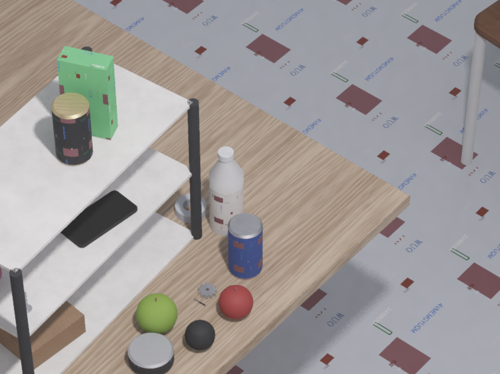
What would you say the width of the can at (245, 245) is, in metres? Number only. 0.06
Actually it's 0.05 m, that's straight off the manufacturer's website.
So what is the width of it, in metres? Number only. 0.05
